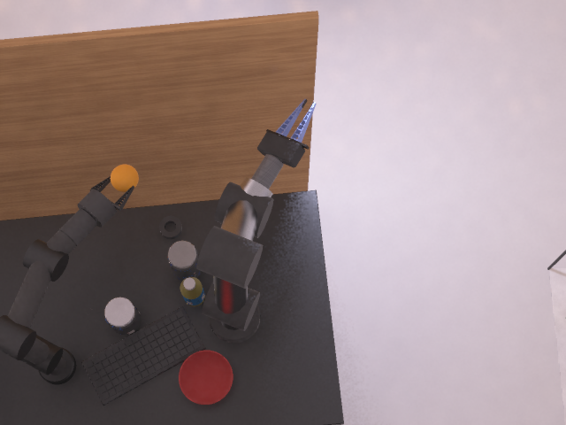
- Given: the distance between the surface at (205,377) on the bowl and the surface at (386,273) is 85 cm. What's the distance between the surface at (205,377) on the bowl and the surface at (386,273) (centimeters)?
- Straight line: 85 cm.
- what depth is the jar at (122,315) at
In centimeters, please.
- That's 209 cm.
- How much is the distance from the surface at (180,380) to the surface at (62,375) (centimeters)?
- Straight line: 26 cm.
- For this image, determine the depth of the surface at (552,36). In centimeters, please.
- That's 305 cm.
